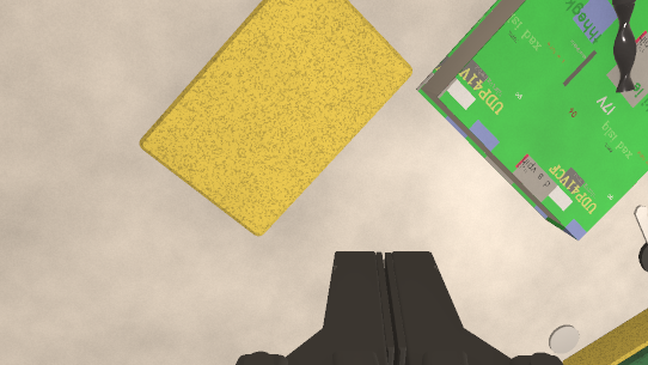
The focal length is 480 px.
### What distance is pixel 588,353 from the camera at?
31.9 cm

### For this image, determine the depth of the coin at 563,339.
31.9 cm

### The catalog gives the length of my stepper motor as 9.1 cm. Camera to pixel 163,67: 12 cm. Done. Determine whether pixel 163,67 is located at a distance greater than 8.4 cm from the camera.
Yes

